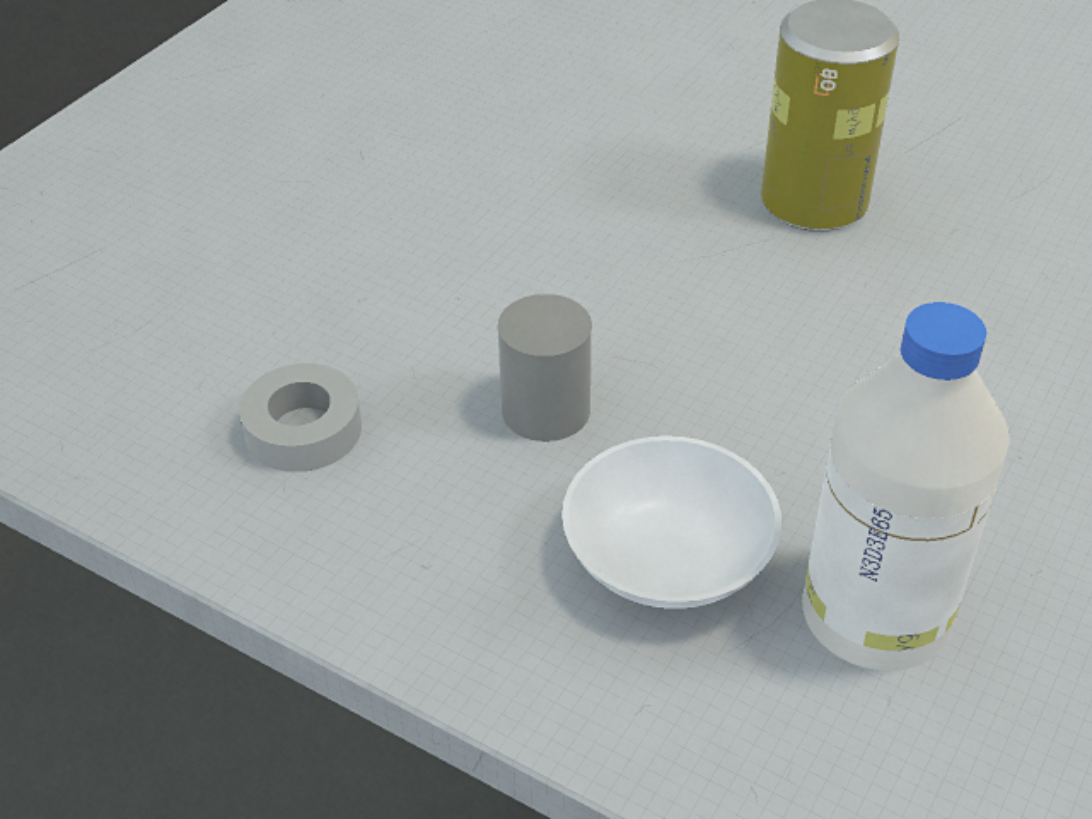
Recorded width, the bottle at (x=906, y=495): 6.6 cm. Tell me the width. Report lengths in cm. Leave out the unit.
6.6
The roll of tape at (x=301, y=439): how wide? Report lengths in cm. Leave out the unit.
6
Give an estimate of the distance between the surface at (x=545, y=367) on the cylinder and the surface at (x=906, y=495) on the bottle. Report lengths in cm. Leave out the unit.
21.1
